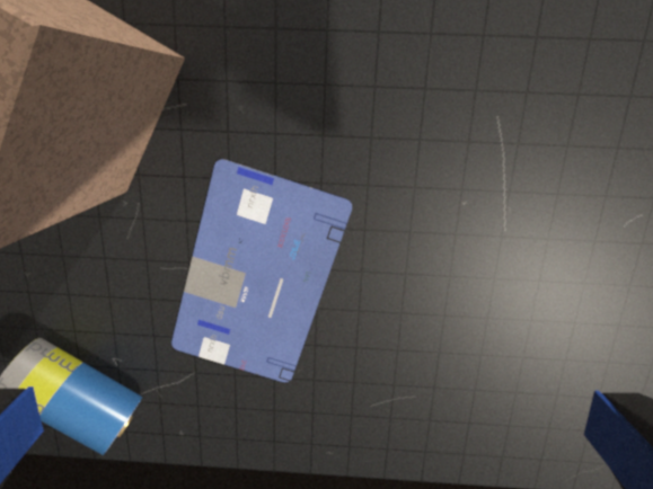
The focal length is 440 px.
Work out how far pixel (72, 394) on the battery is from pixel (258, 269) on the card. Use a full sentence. Measured point to point, pixel (72, 394) on the battery and pixel (258, 269) on the card are 8.9 cm apart.
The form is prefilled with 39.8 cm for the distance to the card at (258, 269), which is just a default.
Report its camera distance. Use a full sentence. Along the camera's viewing axis, the card at (258, 269) is 17.8 cm out.
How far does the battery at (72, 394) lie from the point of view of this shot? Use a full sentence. The depth of the battery at (72, 394) is 17.5 cm.
